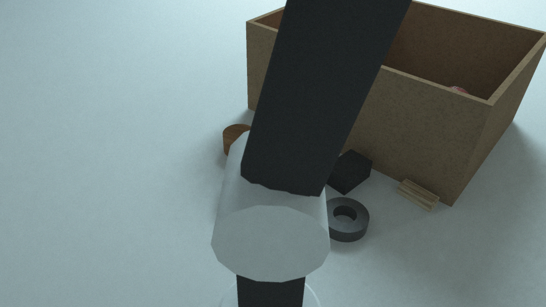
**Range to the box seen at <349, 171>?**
roughly 60.1 centimeters

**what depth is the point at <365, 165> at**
roughly 61.4 centimeters

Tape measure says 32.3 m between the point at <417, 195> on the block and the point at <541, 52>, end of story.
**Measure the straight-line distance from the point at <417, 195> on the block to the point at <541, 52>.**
About 32.3 centimeters, going by the photo. Is 32.3 m a typo?

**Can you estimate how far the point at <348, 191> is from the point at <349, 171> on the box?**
roughly 3.2 centimeters

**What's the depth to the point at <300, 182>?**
roughly 26.8 centimeters

